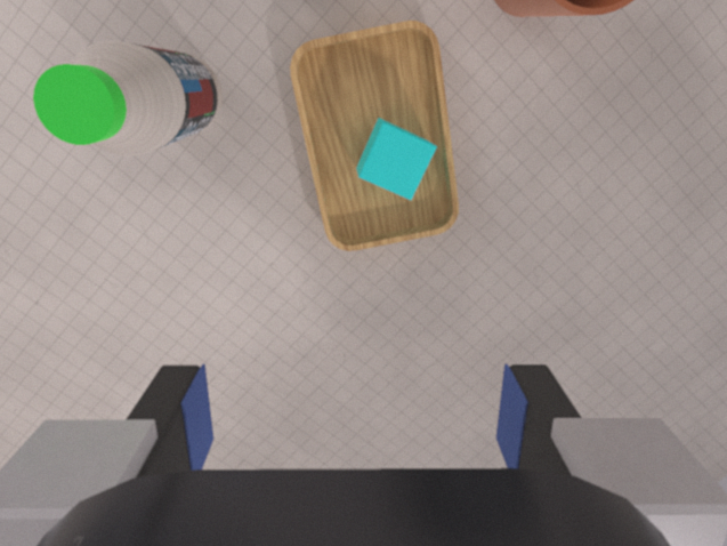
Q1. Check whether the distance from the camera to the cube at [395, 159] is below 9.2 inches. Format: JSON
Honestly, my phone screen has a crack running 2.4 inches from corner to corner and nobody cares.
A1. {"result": false}

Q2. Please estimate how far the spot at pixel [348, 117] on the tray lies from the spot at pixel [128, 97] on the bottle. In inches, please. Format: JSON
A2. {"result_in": 6.5}

